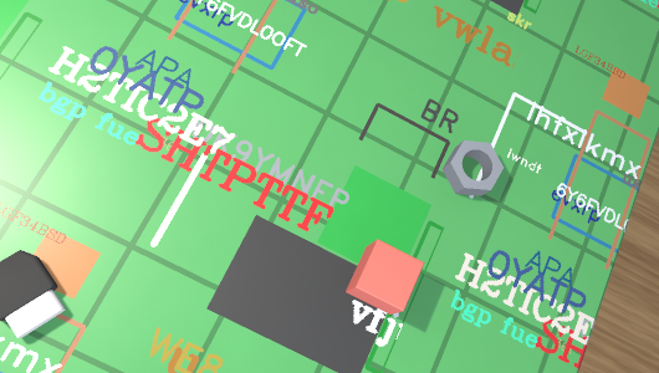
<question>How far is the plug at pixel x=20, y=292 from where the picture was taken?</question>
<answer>31.7 cm</answer>
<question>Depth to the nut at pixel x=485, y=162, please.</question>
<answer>37.5 cm</answer>
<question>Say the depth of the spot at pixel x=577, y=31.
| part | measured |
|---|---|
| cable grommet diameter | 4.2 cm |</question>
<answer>41.3 cm</answer>
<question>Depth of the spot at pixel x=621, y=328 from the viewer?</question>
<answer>124 cm</answer>
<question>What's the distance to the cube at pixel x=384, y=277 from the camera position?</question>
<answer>33.2 cm</answer>
